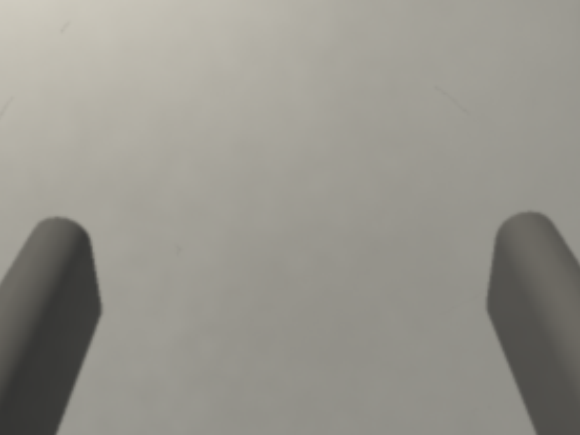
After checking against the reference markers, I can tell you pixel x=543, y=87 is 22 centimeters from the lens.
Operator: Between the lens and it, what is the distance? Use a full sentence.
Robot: In camera coordinates, pixel x=543, y=87 has a depth of 22 centimeters.
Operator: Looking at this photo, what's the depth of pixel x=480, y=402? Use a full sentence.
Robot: The scene depth at pixel x=480, y=402 is 23 centimeters.
